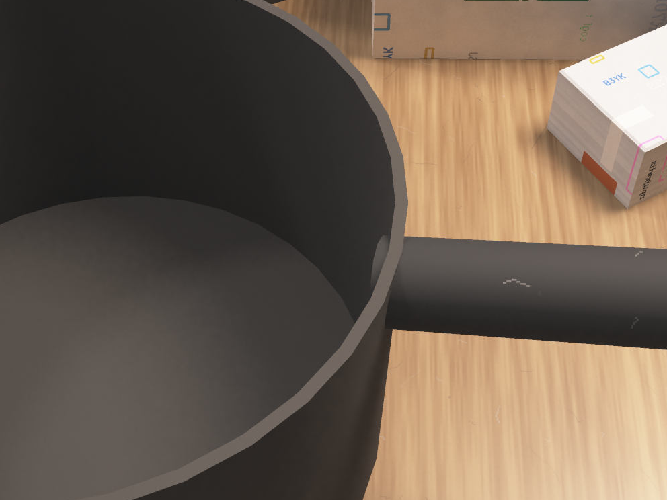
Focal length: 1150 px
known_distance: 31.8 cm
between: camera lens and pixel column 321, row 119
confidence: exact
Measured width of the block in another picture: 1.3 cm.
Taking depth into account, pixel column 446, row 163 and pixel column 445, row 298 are 15.9 cm apart.
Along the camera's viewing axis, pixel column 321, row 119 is 31.8 cm out.
